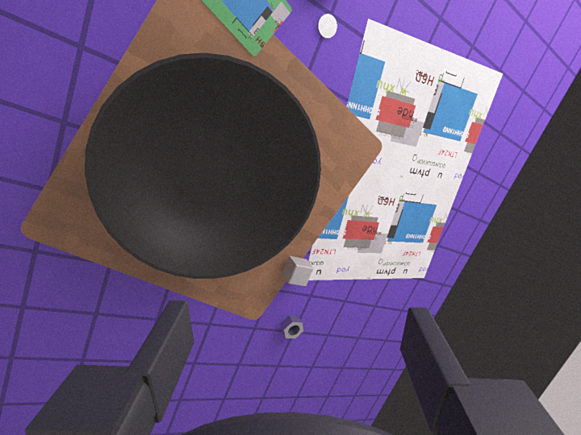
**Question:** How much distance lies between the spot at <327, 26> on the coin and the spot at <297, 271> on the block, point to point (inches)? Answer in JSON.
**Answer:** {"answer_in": 9.9}

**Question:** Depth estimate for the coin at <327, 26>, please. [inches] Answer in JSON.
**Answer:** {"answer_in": 11.1}

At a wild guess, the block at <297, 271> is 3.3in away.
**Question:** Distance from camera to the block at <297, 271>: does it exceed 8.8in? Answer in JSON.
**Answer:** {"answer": true}

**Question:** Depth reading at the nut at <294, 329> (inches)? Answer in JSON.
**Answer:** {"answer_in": 15.9}

